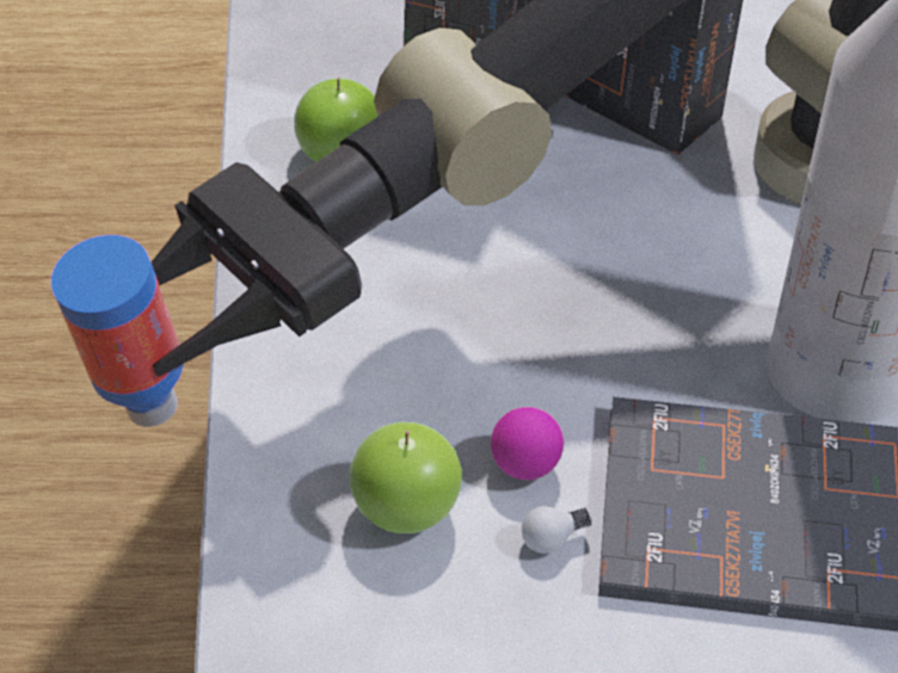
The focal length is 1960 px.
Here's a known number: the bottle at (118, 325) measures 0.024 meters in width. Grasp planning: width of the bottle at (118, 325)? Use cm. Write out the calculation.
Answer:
True size: about 2.4 cm (as stated)
So the width is 2.4 cm.
